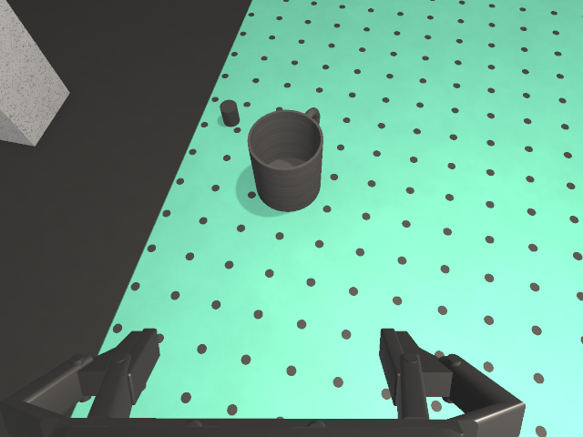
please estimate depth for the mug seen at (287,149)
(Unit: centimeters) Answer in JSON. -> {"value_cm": 52.4}
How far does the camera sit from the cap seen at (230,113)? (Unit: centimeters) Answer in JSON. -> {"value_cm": 54.7}
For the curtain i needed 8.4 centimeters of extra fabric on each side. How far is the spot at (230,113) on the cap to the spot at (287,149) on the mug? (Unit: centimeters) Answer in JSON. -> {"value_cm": 9.7}
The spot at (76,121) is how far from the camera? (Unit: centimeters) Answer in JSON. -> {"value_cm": 170.3}
